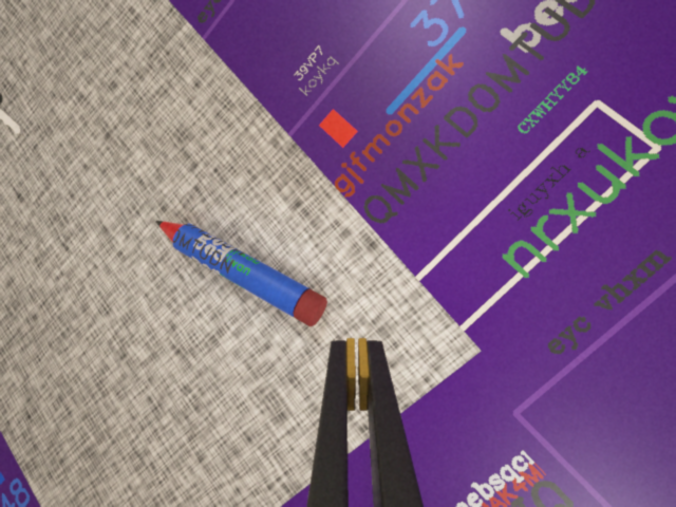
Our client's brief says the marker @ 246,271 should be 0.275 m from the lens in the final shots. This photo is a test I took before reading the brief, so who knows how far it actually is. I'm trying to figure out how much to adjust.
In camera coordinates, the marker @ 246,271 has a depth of 0.178 m.
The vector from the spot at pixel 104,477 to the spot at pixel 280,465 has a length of 0.116 m.
